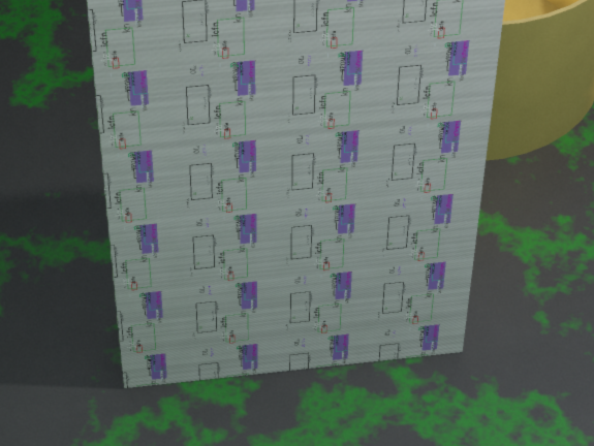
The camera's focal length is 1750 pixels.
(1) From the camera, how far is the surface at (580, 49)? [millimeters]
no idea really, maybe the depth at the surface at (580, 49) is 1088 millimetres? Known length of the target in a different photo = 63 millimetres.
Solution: about 1095 millimetres
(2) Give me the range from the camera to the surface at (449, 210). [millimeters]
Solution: about 931 millimetres
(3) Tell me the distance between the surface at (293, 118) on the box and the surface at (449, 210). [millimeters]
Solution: about 114 millimetres
